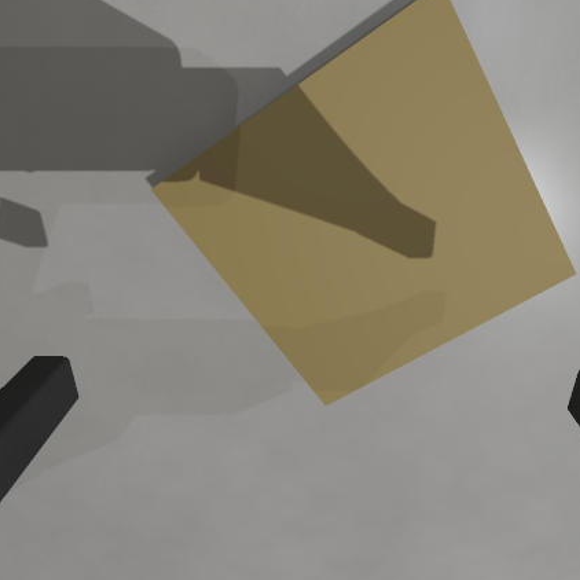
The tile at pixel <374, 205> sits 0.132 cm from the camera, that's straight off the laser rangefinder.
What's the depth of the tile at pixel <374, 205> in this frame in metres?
Roughly 0.132 m. The 0.132 cm figure must have the wrong number or unit.
